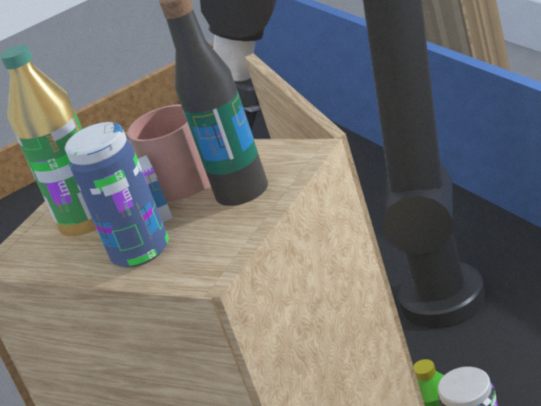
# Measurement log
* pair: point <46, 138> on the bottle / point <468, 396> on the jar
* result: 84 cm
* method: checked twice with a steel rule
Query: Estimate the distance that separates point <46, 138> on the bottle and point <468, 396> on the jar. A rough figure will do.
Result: 84 cm.
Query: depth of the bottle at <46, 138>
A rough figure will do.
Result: 153 cm.
